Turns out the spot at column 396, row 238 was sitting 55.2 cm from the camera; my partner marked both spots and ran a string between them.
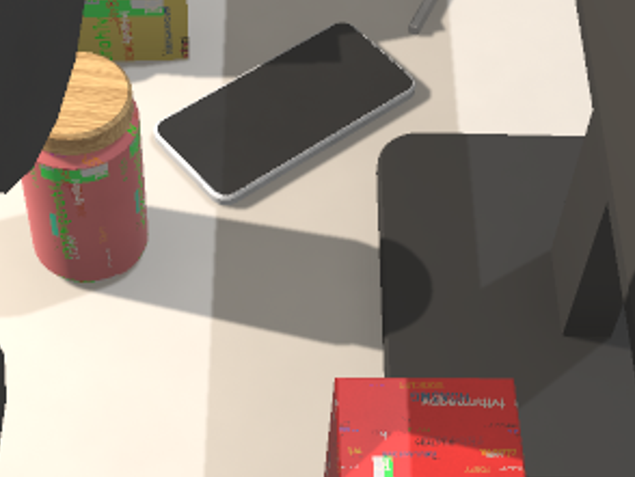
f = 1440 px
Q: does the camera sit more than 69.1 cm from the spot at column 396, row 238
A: no
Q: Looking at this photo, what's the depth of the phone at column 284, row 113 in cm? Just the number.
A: 59
